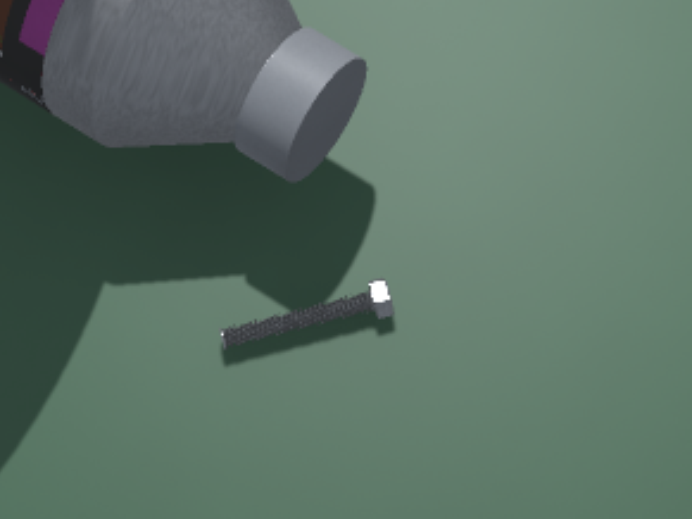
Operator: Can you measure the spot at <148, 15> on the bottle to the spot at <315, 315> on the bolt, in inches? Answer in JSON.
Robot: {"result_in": 2.9}
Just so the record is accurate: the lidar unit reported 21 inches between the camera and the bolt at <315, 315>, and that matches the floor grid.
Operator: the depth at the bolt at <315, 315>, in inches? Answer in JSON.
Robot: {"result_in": 21}
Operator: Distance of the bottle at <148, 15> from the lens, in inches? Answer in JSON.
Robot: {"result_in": 20}
